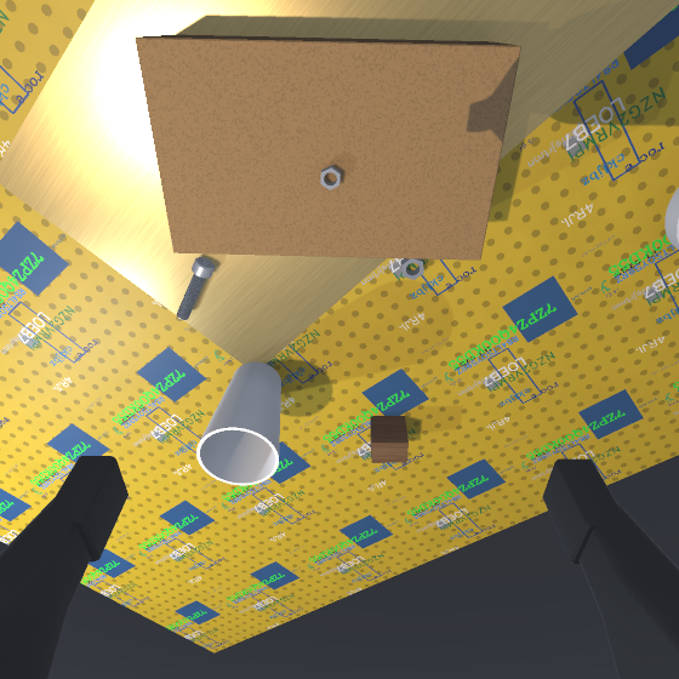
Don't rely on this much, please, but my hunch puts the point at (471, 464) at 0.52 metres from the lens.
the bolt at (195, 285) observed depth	0.44 metres
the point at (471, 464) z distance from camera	0.59 metres
